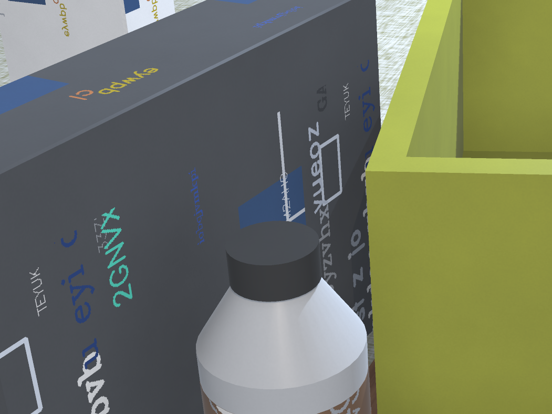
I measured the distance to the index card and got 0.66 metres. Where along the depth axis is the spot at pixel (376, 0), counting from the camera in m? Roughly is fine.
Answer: 1.02 metres
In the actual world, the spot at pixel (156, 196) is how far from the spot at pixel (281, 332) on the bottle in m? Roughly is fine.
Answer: 0.07 metres
